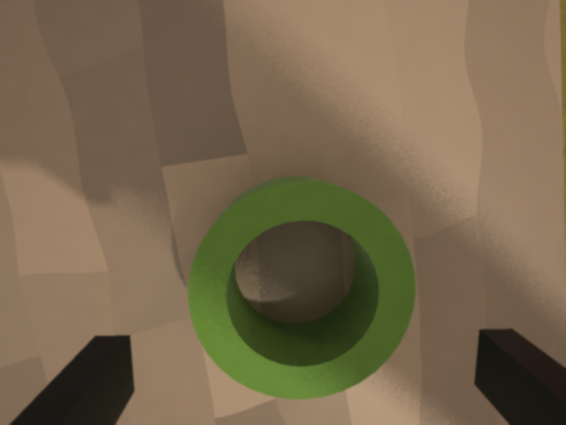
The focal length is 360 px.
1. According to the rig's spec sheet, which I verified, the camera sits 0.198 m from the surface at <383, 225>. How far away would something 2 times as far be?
0.396 m
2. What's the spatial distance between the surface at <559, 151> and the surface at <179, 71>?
roughly 0.266 m
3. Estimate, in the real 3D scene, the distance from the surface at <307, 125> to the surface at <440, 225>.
roughly 0.119 m
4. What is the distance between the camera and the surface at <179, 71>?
roughly 0.232 m
